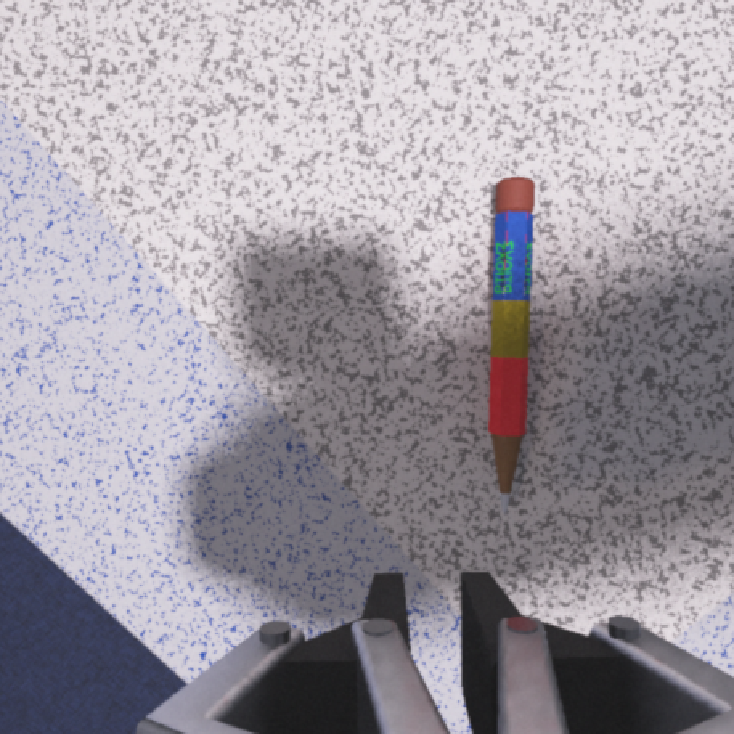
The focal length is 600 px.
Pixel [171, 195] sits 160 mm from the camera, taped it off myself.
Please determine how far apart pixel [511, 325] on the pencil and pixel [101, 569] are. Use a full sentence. A string stretched from pixel [511, 325] on the pencil to pixel [101, 569] would measure 130 mm.
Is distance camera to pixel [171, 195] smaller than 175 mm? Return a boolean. true
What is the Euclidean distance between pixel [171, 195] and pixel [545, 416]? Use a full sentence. Measured point to point, pixel [171, 195] and pixel [545, 416] are 115 mm apart.
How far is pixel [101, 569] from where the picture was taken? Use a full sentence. The camera is separated from pixel [101, 569] by 170 mm.
